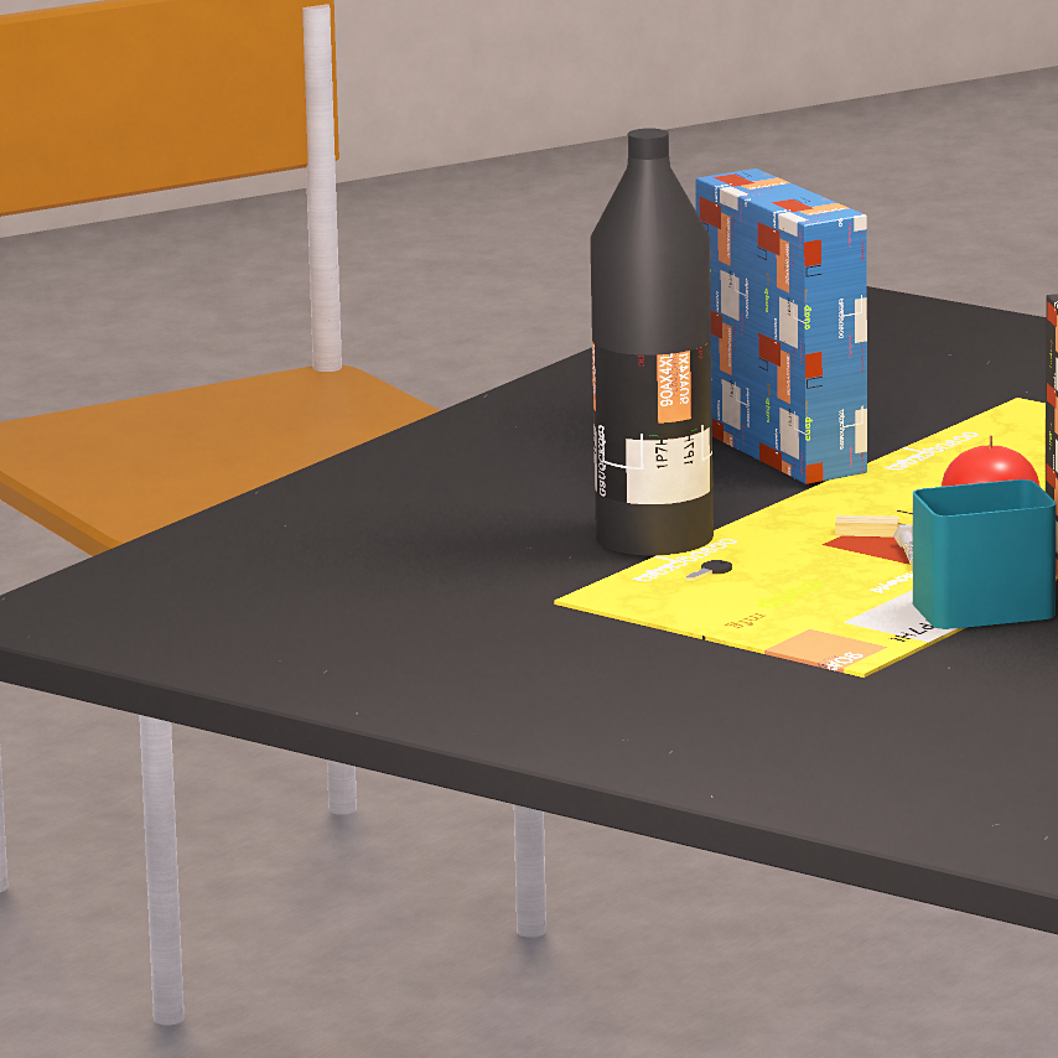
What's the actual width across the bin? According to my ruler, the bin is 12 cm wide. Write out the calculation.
True span = 12.0 cm, as given
No estimate is needed, so the answer is 12.0 cm.
